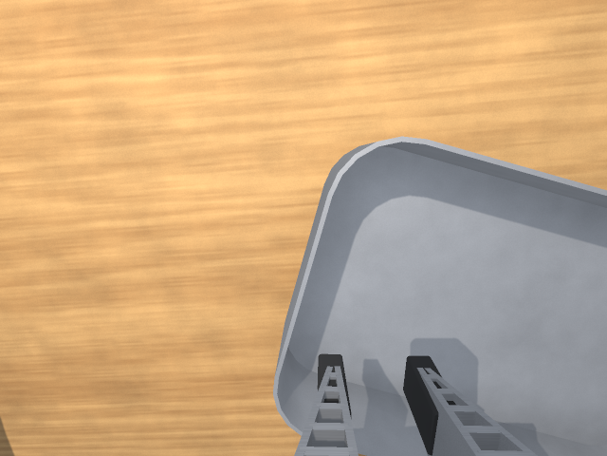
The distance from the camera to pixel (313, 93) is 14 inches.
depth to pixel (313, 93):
14 inches
